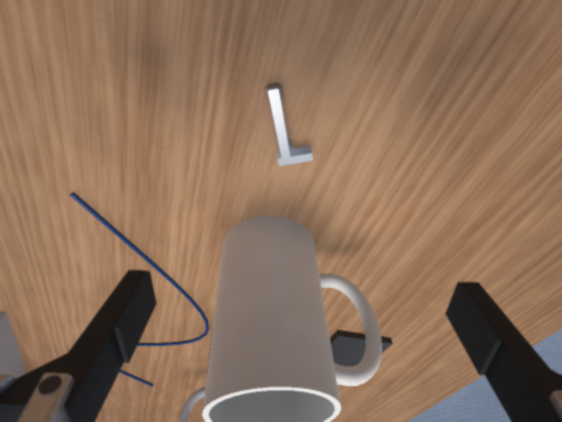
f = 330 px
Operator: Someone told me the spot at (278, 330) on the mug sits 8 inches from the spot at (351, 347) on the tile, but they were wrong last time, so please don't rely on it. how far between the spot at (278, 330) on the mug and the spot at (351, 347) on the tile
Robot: about 8.8 inches
